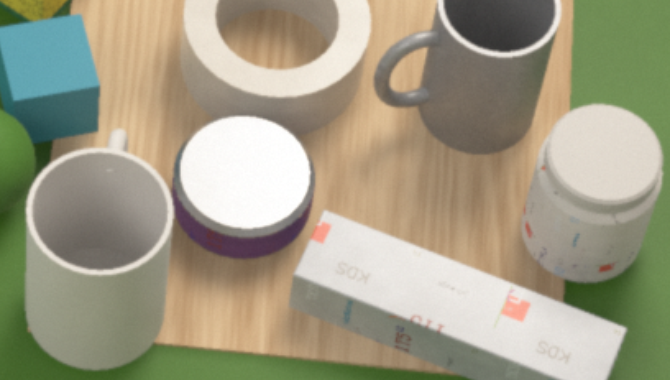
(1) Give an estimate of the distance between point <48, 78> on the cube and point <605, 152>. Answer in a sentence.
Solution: As the crow flies, point <48, 78> on the cube to point <605, 152> is 0.33 meters.
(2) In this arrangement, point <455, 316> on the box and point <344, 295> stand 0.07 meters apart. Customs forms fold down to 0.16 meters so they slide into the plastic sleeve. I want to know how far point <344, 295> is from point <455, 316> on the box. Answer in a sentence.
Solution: The segment joining point <455, 316> on the box and point <344, 295> has a length of 0.07 meters.
